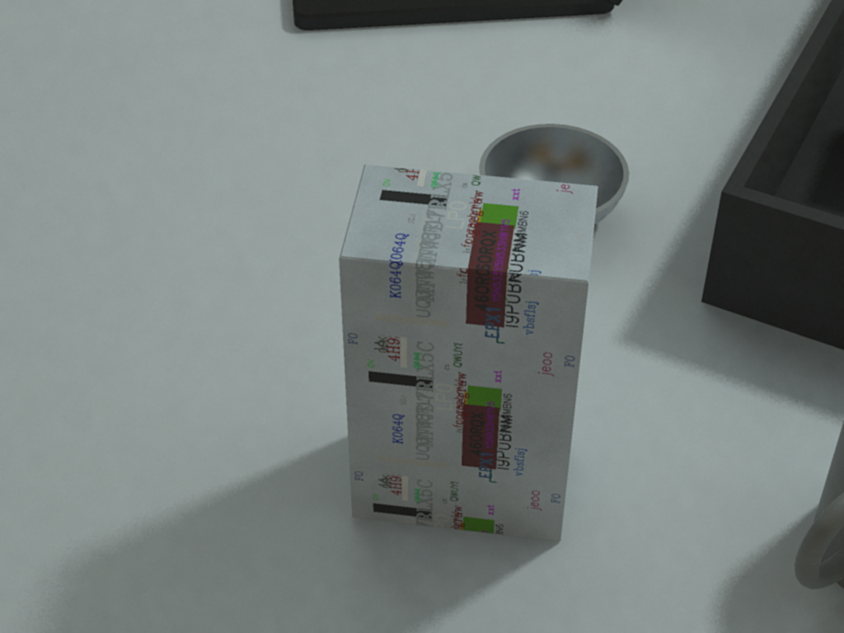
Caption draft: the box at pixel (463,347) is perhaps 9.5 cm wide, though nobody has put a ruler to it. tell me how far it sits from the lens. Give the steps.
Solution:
Real size ≈ 9.4 cm
Endpoints: (343, 340), (579, 363)
Size in the image = √((579 - 343)² + (363 - 340)²) = 237 px
Focal length ≈ 1520 px
Depth = focal length × real size / size in the image = 1520 × 9.4 / 237 = 60.3 cm
